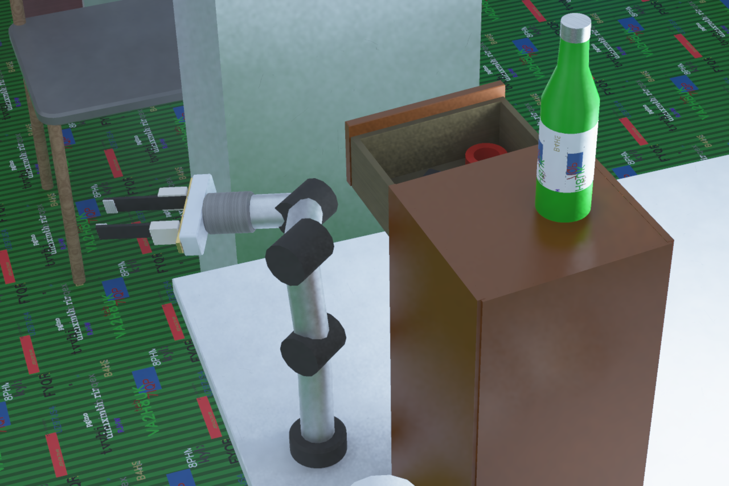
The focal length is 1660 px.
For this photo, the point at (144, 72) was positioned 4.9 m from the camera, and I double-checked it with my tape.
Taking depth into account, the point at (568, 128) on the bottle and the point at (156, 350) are 2.7 m apart.
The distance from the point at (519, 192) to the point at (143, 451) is 2.3 m.
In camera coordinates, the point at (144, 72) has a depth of 4.9 m.
